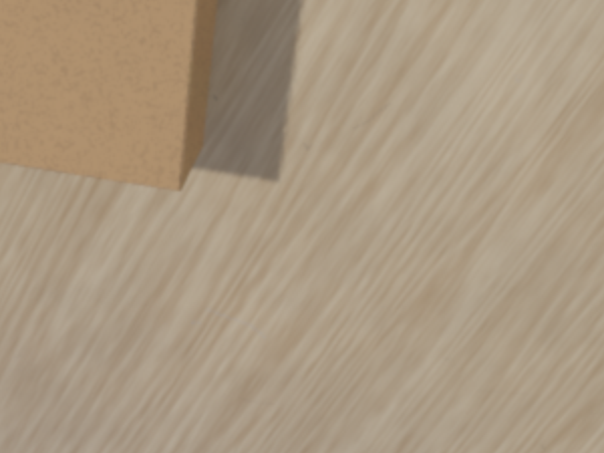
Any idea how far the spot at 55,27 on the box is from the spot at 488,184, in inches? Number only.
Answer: 6.4
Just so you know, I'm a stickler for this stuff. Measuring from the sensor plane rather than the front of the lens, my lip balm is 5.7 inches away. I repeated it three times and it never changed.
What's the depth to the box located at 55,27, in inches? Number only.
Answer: 14.5
